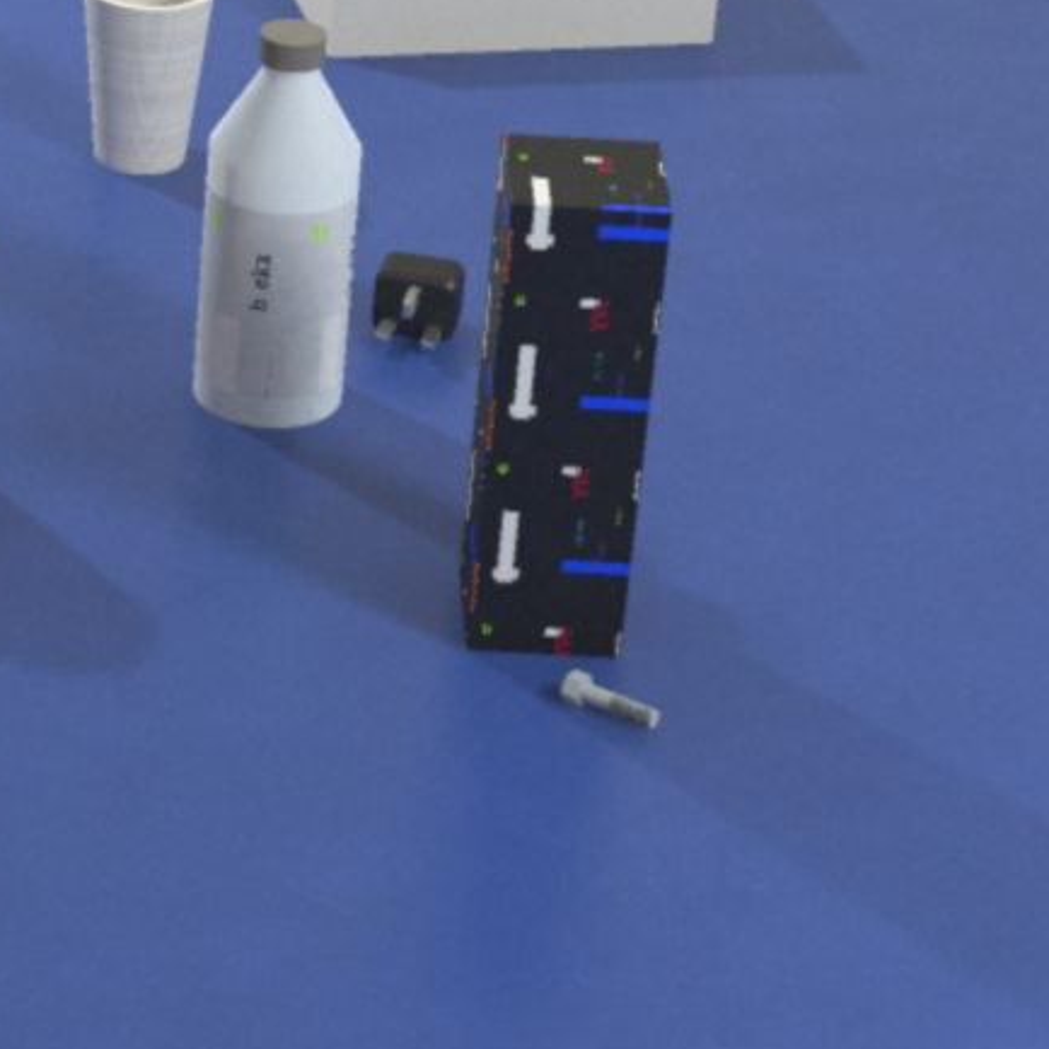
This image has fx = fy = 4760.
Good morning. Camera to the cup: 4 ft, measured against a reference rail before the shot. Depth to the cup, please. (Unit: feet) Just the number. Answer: 4
